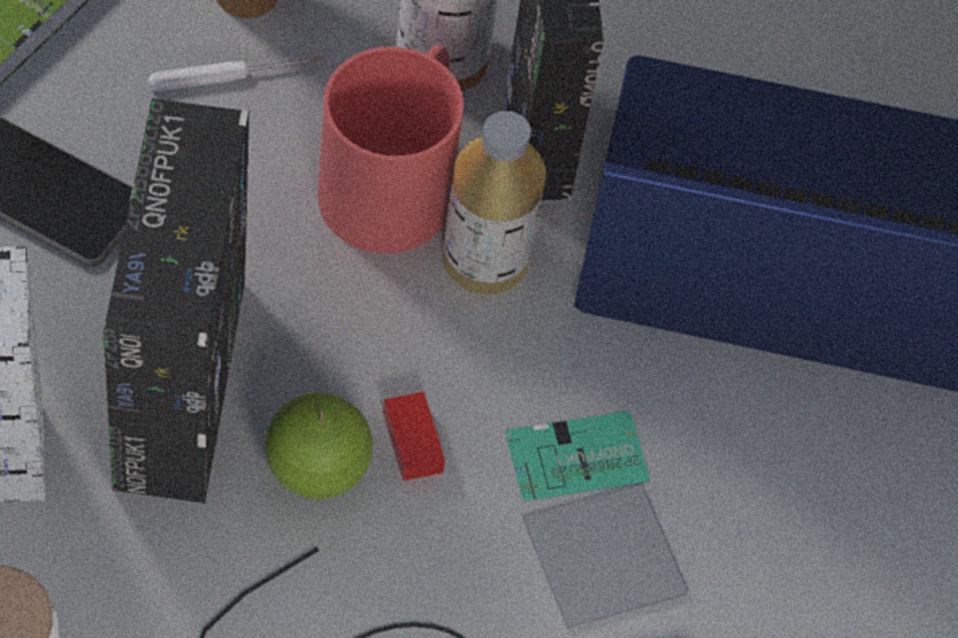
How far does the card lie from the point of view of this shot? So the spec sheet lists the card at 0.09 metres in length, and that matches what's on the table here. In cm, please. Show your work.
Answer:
Physical span ≈ 9.0 cm, as given
Endpoints: (514, 465), (640, 446)
Span in the image = √((640 - 514)² + (465 - 446)²) = 127 px
Focal length ≈ 2730 px
Distance = focal length × physical span / span in the image = 2730 × 9.0 / 127 = 193.5 cm
